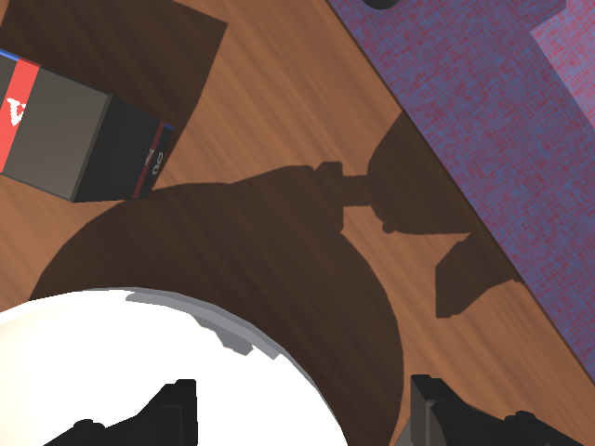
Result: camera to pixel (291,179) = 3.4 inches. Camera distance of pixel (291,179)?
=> 3.4 inches
